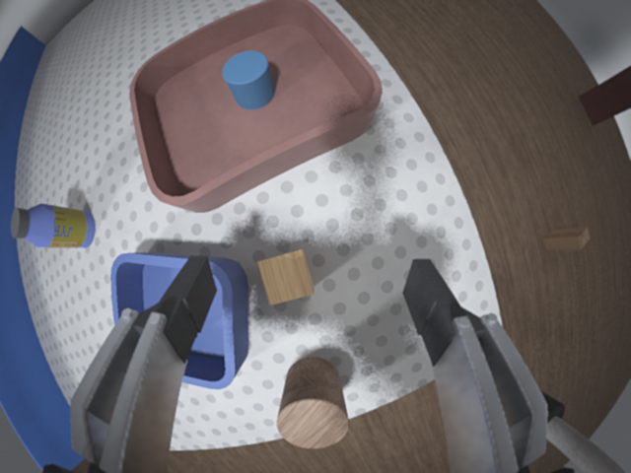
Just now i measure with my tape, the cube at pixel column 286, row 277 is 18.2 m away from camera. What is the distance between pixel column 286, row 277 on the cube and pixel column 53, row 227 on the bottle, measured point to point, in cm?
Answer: 25.4 centimeters.
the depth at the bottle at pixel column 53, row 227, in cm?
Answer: 14.9 centimeters.
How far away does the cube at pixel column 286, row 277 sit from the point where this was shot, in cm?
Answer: About 18.2 centimeters, going by the photo. Is 18.2 m a typo?
